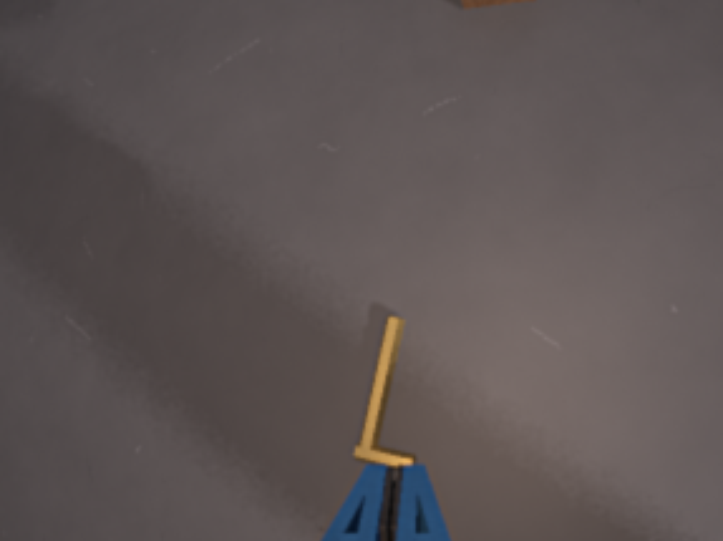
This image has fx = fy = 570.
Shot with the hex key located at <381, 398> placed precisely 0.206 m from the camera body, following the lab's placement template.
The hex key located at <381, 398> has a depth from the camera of 0.206 m.
